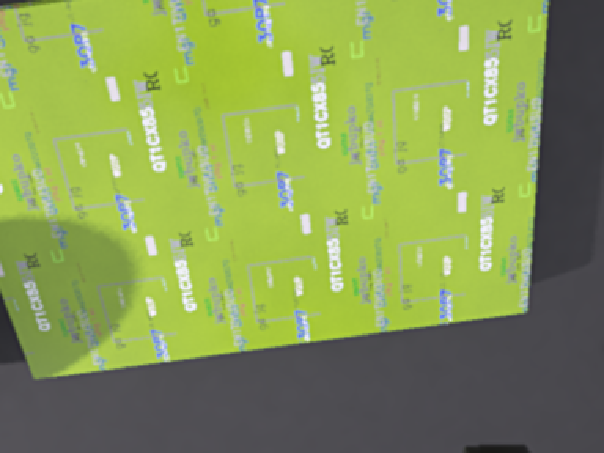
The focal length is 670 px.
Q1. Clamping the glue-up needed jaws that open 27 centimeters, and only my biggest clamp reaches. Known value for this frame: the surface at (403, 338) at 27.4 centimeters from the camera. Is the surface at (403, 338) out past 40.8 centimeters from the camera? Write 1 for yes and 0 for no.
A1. 0

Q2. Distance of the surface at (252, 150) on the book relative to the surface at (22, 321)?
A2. About 10.4 centimeters.

